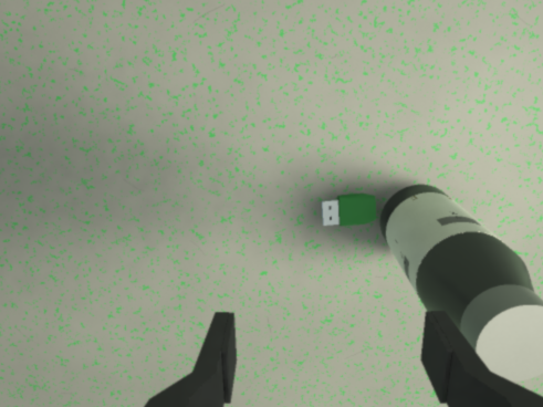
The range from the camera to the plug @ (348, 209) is 9.6 inches.
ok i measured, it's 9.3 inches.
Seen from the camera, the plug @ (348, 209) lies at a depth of 9.3 inches.
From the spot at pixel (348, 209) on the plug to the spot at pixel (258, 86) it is 3.1 inches.
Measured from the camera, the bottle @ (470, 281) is 6.3 inches away.
